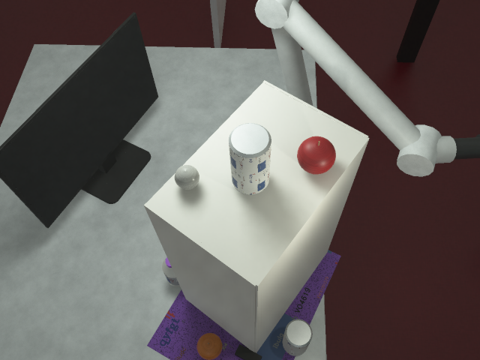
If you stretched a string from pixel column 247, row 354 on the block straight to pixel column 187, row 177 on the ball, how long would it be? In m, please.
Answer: 0.618
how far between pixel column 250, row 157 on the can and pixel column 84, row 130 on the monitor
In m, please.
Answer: 0.736
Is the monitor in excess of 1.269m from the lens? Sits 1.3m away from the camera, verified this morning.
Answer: yes
